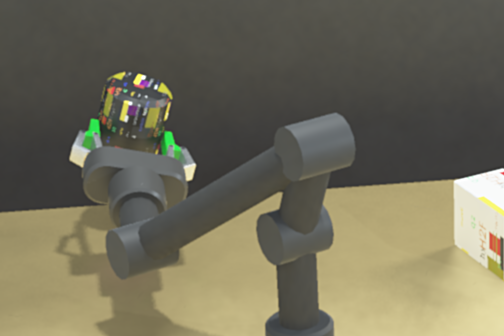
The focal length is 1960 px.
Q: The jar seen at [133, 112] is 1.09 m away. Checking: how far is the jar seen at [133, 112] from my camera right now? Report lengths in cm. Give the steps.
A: Depth: about 109.0 cm, as given
No estimate is needed, so the answer is 109.0 cm.
